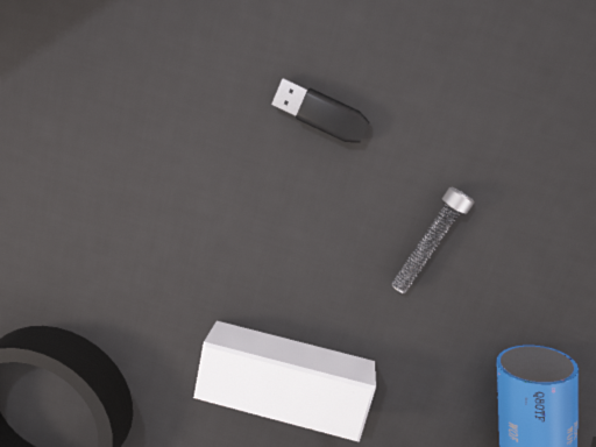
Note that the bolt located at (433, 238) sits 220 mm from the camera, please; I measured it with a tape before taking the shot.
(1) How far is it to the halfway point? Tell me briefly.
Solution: Going by the figure you gave, it's 110 mm.
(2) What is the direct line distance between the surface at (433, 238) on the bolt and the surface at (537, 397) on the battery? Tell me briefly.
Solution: Straight line: 80 mm.
